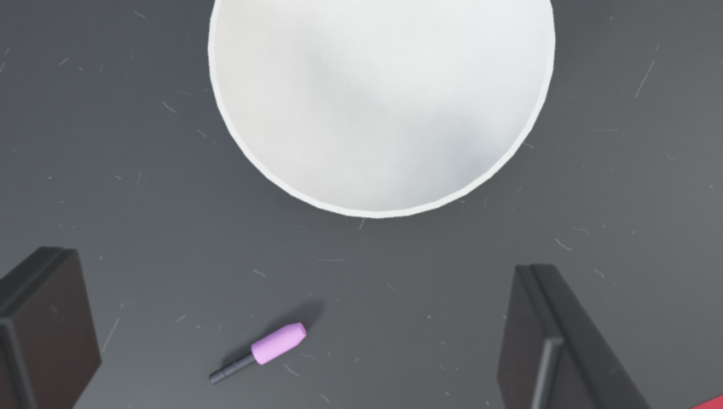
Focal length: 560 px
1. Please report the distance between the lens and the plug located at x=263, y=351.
30.4 cm.
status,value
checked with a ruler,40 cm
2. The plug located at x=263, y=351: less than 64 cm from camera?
Yes.
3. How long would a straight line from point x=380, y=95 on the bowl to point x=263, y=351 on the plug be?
20.2 cm.
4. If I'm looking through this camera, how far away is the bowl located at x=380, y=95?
40.6 cm.
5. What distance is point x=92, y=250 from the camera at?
42.8 cm.
